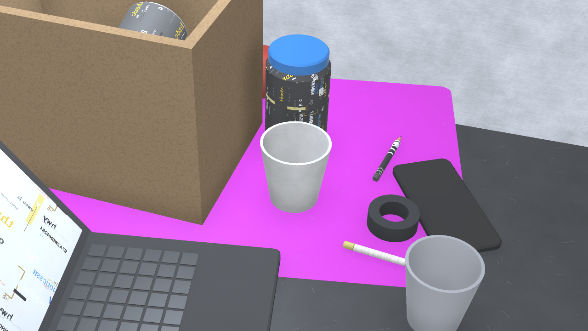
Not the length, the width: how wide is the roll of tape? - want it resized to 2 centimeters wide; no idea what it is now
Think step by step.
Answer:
Distance ≈ 83.2 cm
Edge pixels: (367, 214), (418, 222)
Span in pixels = √((418 − 367)² + (222 − 214)²) = 52 px
Focal length ≈ 780 px
True span = distance × span in pixels ÷ focal length = 83.2 × 52 ÷ 780 = 5.5 cm
